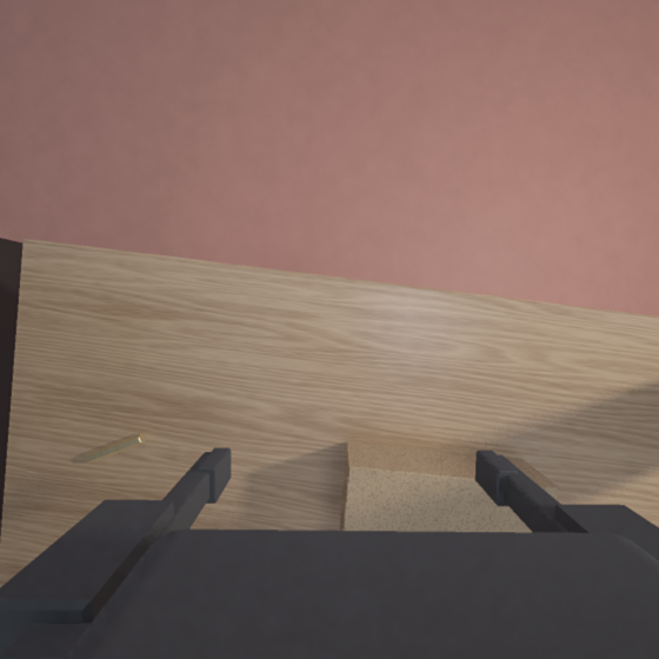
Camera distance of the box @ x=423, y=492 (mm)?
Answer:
roughly 209 millimeters
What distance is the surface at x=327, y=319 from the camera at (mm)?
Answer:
roughly 249 millimeters
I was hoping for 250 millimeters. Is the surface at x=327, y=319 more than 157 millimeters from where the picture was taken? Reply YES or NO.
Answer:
YES
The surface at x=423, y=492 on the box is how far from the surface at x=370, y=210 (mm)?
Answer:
roughly 975 millimeters
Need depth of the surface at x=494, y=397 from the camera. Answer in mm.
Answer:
roughly 247 millimeters
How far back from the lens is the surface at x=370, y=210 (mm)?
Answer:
roughly 1027 millimeters
